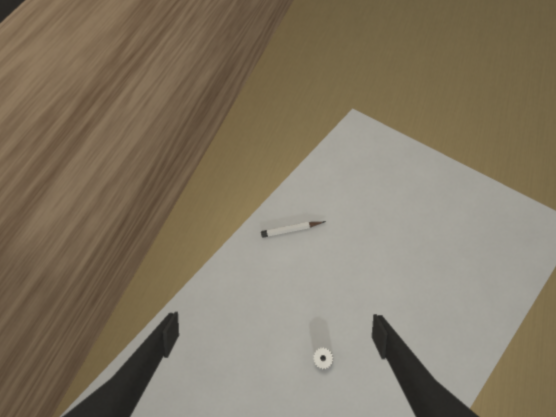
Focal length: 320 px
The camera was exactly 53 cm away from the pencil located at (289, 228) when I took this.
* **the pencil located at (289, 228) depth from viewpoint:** 53 cm
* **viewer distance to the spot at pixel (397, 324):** 44.7 cm
